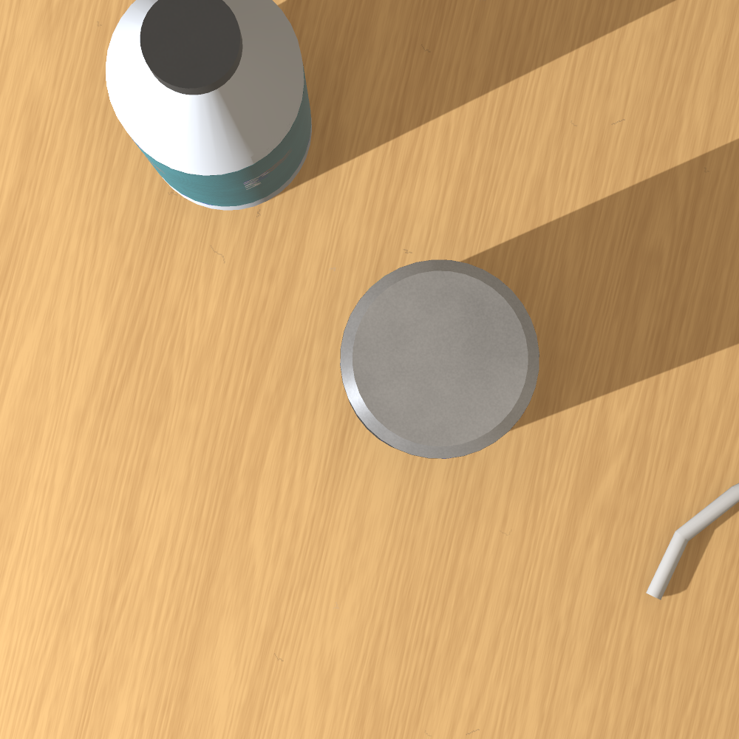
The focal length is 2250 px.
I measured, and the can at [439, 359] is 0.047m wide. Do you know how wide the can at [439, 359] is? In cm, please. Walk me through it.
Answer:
Real size = 4.7 cm (as stated)
Answer: 4.7 cm
